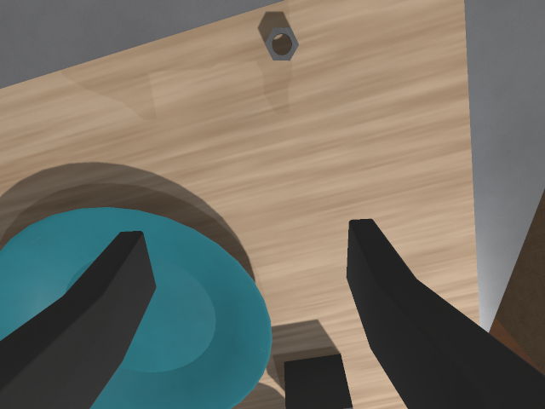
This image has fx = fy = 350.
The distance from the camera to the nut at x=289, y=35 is 7.3 inches.
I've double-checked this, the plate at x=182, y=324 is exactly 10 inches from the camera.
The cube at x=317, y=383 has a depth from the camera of 9.8 inches.
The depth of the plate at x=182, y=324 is 10 inches.
